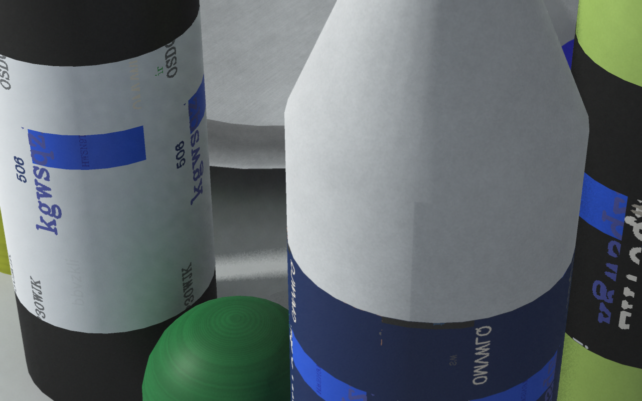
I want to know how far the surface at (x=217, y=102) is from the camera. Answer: ~71.5 cm
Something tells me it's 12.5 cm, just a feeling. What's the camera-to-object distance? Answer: ~71.5 cm
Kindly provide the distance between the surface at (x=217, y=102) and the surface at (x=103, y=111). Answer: ~25 cm
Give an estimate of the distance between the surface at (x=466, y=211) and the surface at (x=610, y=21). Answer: ~13.3 cm
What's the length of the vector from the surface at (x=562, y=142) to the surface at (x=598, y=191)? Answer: ~13.7 cm
